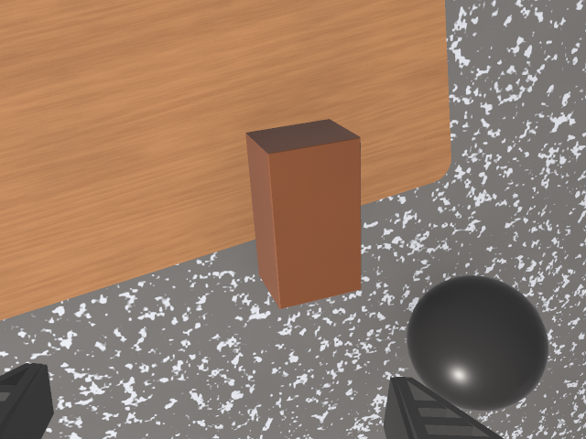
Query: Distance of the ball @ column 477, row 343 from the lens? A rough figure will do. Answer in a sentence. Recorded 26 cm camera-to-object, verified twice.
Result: The camera is separated from the ball @ column 477, row 343 by 26 cm.
